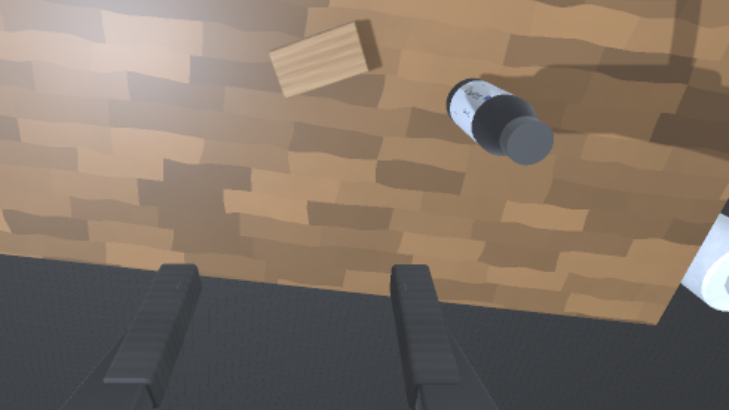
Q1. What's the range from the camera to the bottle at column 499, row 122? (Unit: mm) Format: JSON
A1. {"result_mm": 296}

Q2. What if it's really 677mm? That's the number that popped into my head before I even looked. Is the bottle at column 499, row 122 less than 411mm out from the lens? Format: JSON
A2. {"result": true}

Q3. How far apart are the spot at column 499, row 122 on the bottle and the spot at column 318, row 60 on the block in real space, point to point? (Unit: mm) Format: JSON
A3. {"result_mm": 154}

